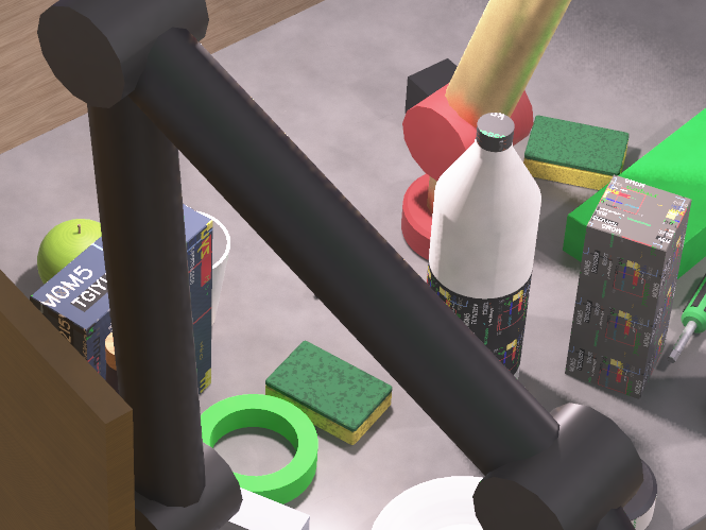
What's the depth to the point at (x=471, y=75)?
Its depth is about 2.31 meters.
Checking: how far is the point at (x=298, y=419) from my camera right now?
Depth: 2.29 meters.
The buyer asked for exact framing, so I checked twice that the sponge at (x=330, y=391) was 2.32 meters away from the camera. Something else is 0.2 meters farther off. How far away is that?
It works out to 2.52 meters.
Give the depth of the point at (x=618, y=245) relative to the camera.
2.25 meters.
